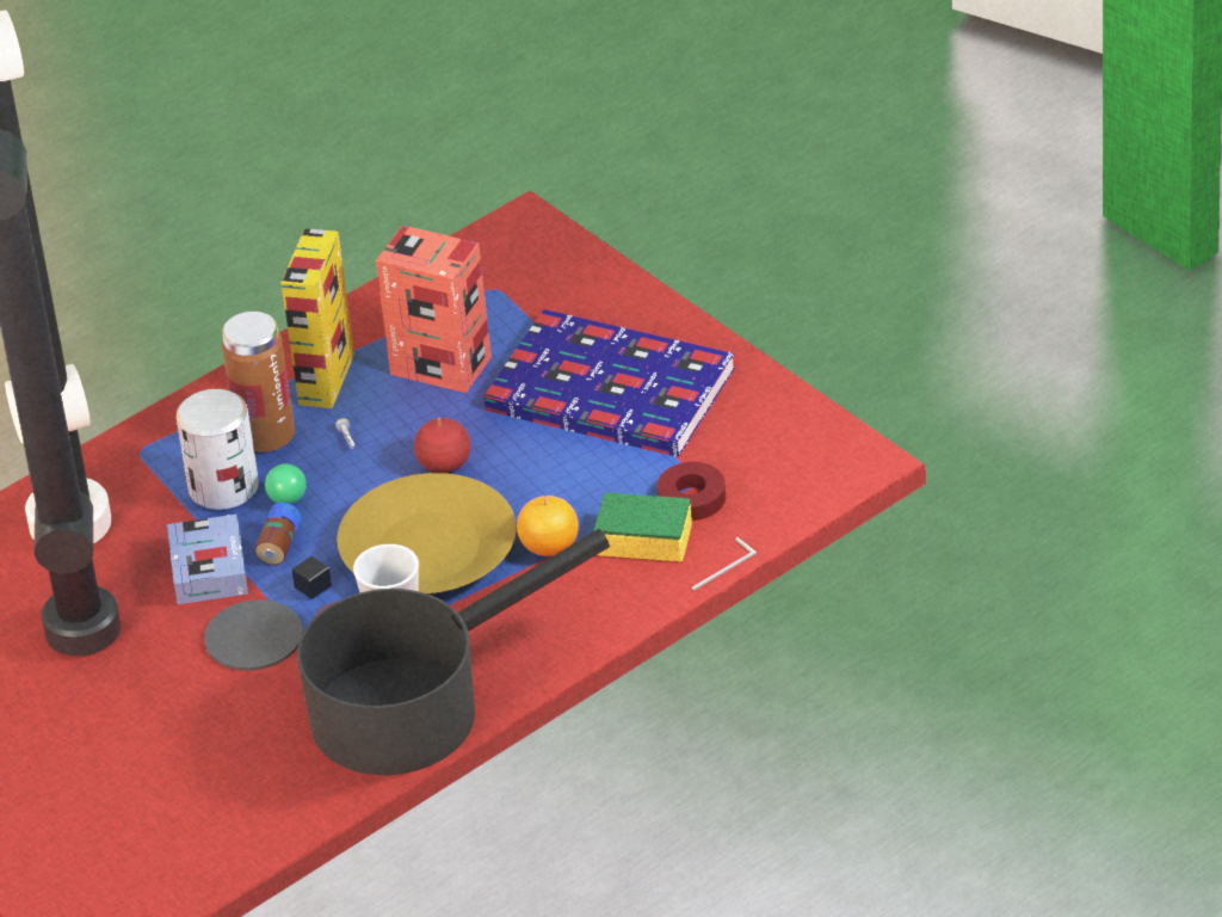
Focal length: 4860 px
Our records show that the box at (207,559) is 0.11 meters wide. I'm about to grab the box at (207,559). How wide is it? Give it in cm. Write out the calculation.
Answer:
Real span = 11.0 cm (as stated)
So the width is 11.0 cm.
